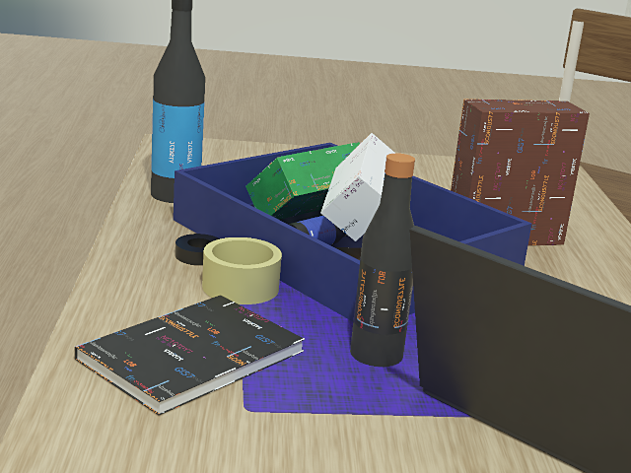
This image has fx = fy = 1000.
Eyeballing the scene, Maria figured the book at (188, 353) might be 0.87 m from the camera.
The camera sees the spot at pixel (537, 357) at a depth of 0.904 m.
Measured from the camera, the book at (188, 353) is 1.053 m away.
